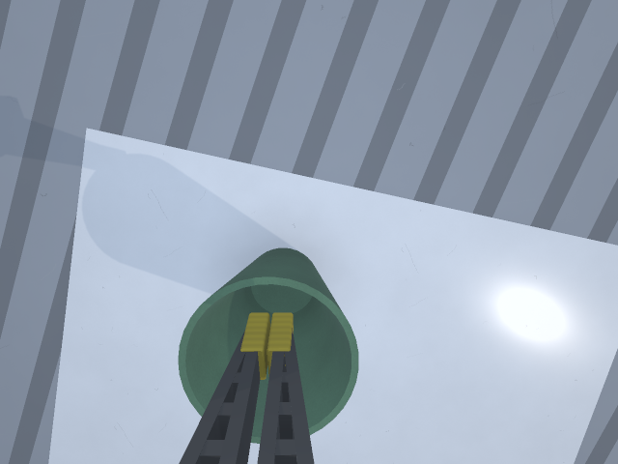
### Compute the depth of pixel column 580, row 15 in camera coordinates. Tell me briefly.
About 8.6 inches from the camera.

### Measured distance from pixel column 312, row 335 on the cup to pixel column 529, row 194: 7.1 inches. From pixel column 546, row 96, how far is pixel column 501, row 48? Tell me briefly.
1.7 inches

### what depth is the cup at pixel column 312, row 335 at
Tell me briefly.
The depth is 8 inches.

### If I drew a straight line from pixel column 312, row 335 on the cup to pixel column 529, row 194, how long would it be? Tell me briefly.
Straight line: 7.1 inches.

